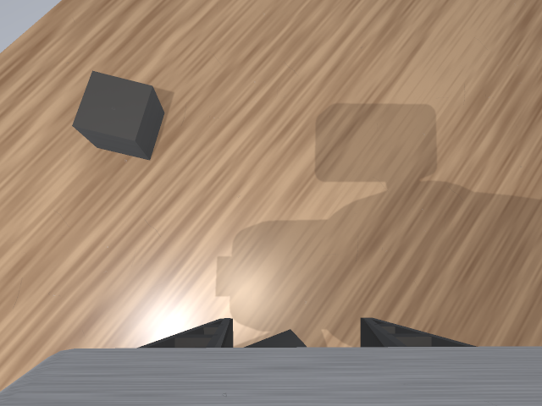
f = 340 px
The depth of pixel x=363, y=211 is 263 millimetres.
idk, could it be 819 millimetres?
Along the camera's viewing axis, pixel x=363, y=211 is 263 millimetres out.
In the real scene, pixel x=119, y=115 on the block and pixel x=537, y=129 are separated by 336 millimetres, point to point.
